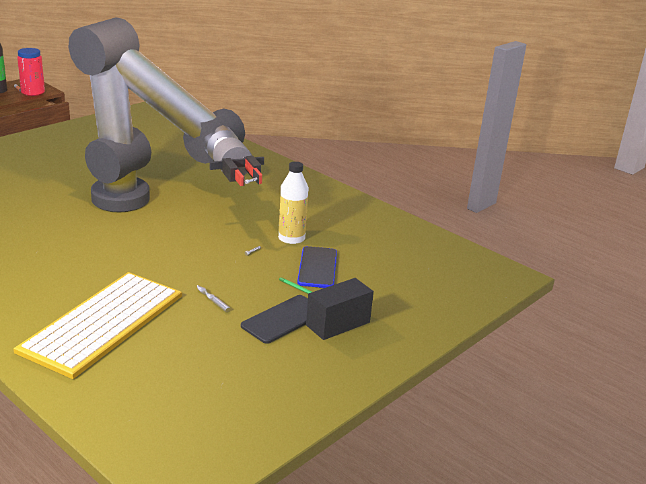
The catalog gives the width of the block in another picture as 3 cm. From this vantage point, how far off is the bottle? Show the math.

Physical span ≈ 5.8 cm
Endpoints: (280, 201), (306, 203)
Span in pixels = √((306 − 280)² + (203 − 201)²) = 26 px
Focal length ≈ 830 px
Depth = focal length × physical span ÷ span in pixels = 830 × 5.8 ÷ 26 = 185.2 cm
